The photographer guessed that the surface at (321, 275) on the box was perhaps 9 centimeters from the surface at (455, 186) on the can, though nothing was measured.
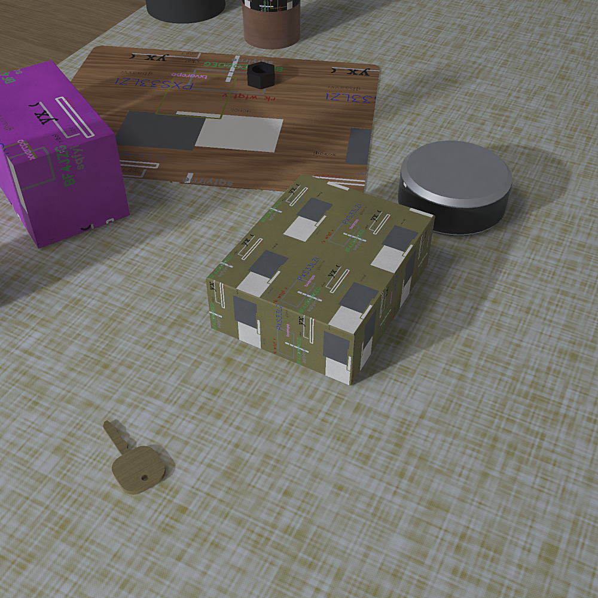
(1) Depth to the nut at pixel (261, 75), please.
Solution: Its depth is about 74.9 centimeters.
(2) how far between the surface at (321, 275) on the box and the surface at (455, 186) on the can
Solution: It's about 15.2 centimeters.
